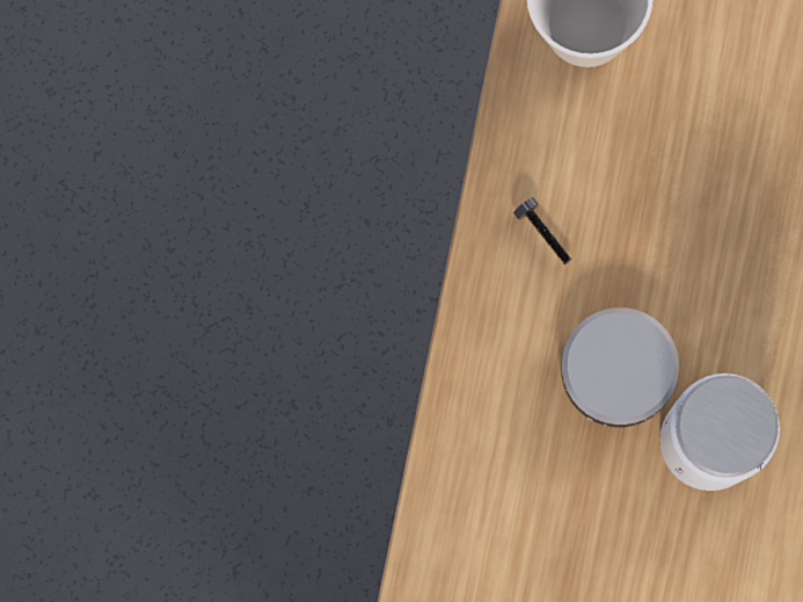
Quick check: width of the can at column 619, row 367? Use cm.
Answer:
About 8 centimeters
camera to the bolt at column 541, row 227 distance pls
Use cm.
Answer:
About 153 centimeters
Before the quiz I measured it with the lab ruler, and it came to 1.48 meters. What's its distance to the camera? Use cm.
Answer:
148 centimeters
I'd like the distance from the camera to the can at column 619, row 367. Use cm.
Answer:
About 144 centimeters
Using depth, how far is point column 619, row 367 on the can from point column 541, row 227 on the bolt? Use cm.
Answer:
About 12 centimeters
